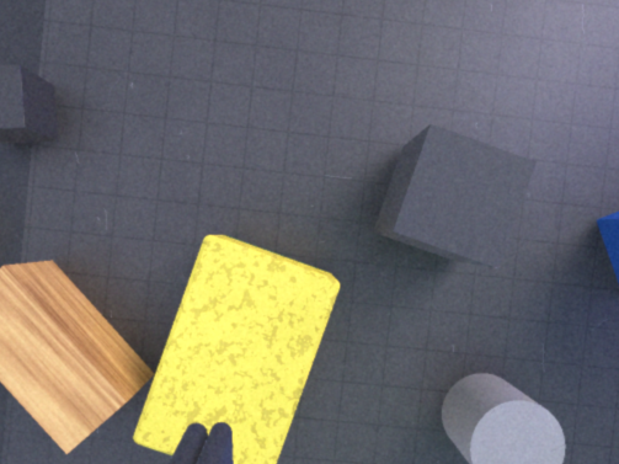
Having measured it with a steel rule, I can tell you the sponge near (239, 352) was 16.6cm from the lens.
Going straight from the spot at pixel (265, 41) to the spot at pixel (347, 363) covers 15.4cm.
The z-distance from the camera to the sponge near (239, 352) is 16.6cm.
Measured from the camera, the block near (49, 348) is 16.6cm away.
